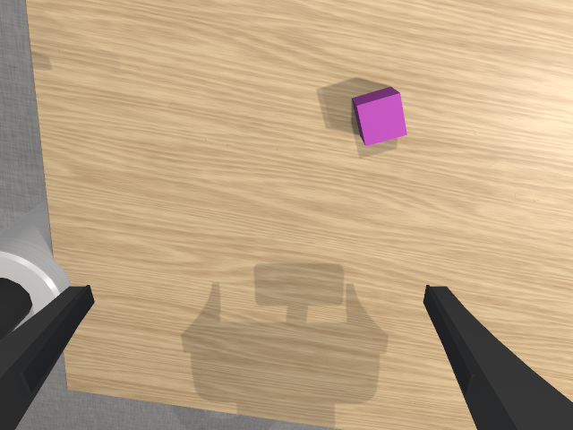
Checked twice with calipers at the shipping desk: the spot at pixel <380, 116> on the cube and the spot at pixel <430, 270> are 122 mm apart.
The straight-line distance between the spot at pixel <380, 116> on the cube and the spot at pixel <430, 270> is 122 mm.
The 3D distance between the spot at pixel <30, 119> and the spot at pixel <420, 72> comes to 884 mm.
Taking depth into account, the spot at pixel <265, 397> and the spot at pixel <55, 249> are 202 mm apart.
